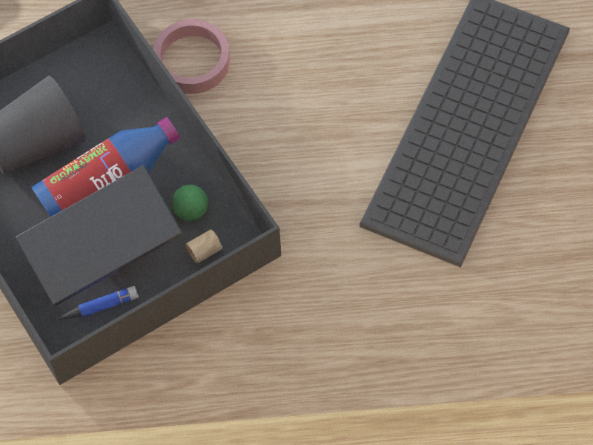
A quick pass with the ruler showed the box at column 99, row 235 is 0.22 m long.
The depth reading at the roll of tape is 2.87 m.
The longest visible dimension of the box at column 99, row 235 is 0.22 m.
